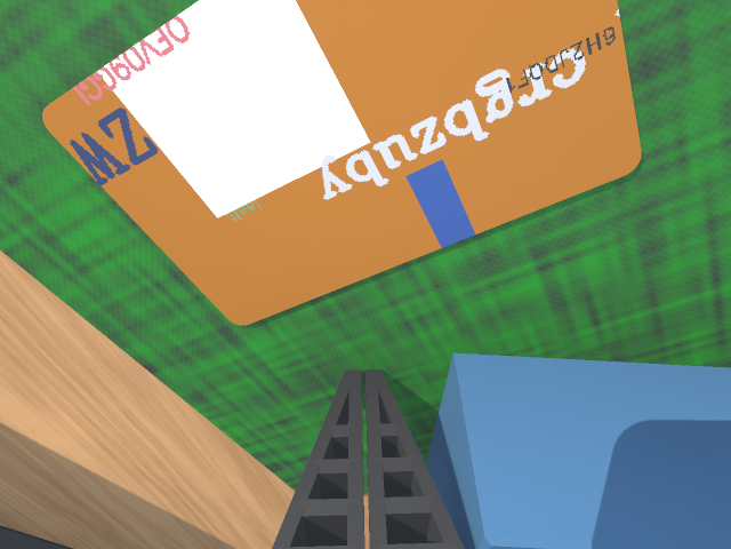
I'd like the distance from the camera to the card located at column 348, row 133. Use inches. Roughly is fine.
Somewhere near 3 inches.
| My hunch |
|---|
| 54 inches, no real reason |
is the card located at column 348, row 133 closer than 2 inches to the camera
No.
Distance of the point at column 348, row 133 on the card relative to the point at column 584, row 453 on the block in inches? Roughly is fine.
3 inches
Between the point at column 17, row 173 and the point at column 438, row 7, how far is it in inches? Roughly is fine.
They're about 3 inches apart.
